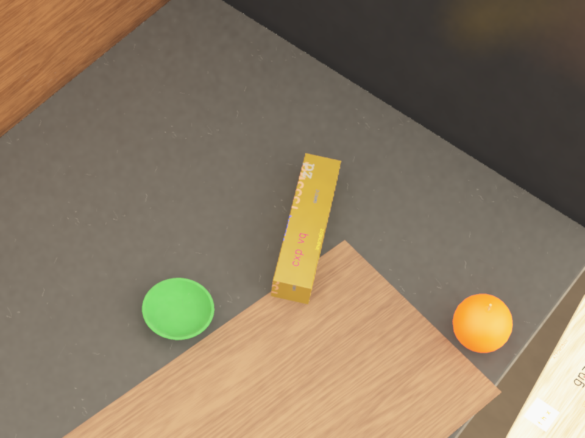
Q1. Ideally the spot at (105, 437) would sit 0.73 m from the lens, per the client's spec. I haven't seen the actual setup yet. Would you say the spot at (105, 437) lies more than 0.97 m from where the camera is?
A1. Yes

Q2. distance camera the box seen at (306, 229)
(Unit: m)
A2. About 1.42 m

